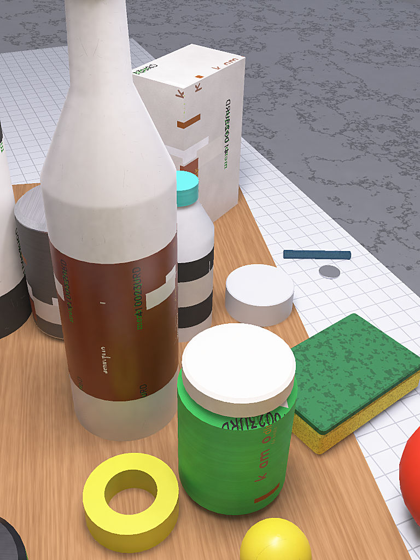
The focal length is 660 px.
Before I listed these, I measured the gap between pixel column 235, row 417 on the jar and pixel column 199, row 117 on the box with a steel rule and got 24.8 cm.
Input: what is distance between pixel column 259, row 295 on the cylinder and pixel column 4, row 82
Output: 49.4 cm
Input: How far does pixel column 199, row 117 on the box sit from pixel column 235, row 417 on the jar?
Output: 24.8 cm
